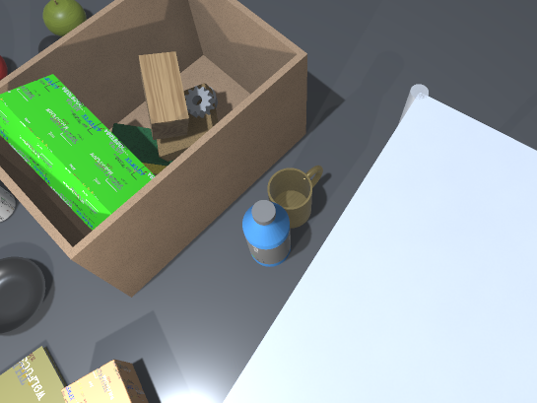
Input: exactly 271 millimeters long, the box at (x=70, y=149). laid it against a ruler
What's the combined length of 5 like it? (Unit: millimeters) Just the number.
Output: 1355
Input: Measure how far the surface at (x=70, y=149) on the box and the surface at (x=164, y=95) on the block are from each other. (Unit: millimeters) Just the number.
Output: 201
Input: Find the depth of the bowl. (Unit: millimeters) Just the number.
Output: 1039
